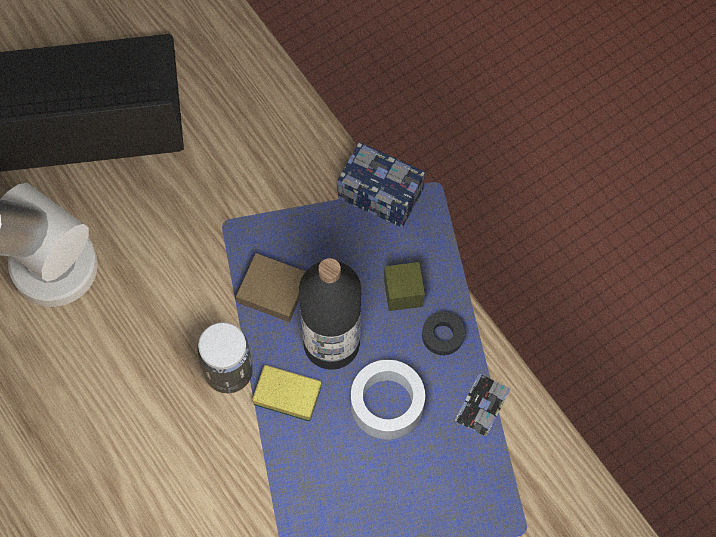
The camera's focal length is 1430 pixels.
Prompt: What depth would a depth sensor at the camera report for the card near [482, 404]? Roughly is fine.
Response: I'd say 7 ft.

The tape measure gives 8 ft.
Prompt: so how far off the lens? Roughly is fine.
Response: 8 ft from the camera.

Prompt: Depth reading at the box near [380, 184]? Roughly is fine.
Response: The camera is 8 ft from the box near [380, 184].

